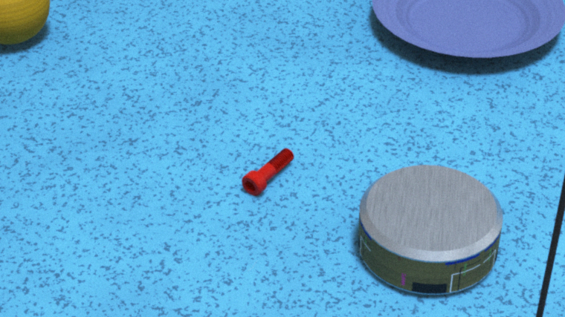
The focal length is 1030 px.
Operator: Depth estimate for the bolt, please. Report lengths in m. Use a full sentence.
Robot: The distance from the camera to the bolt is 0.666 m.
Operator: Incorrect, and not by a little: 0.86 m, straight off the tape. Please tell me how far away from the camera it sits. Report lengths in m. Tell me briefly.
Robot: The scene depth at the bolt is 0.86 m.
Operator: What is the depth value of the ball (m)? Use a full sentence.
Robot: In camera coordinates, the ball has a depth of 0.973 m.
